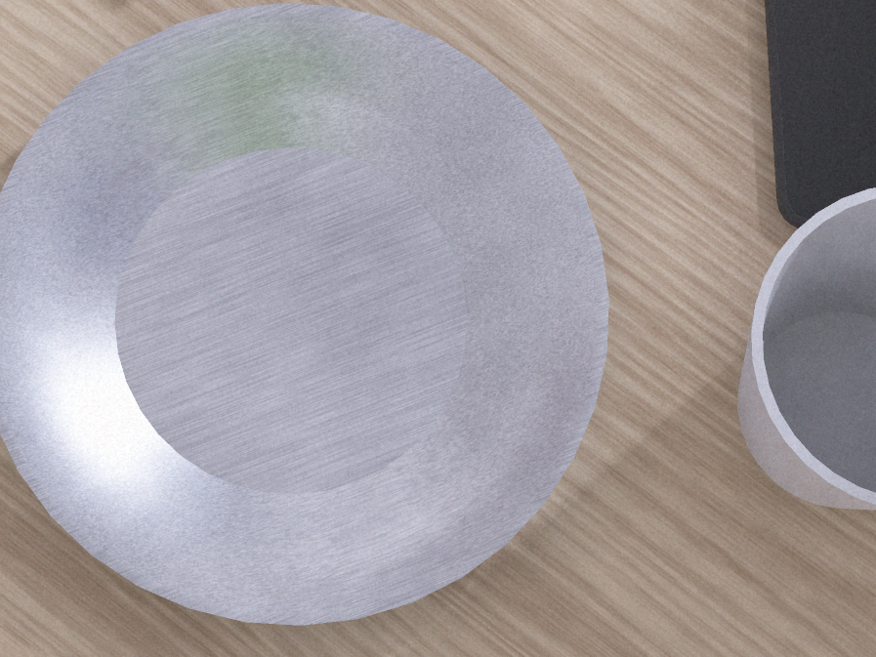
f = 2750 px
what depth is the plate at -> Approx. 0.827 m.
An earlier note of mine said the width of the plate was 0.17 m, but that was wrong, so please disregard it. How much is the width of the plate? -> Approx. 0.186 m.
